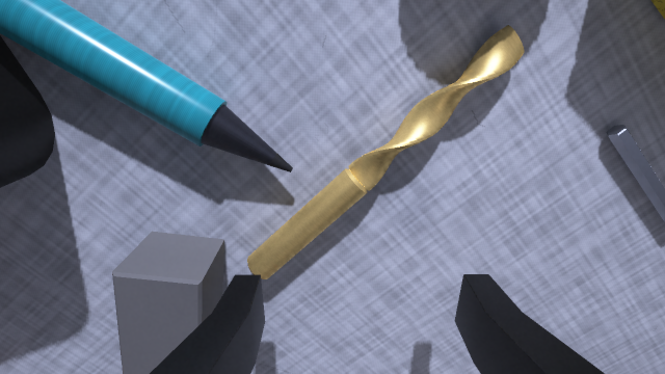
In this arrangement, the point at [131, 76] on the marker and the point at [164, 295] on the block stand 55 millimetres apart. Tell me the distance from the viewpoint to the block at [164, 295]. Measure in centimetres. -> 8.8cm
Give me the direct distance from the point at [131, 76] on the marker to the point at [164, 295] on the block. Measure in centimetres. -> 5.5cm
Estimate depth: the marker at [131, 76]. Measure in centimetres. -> 7.8cm
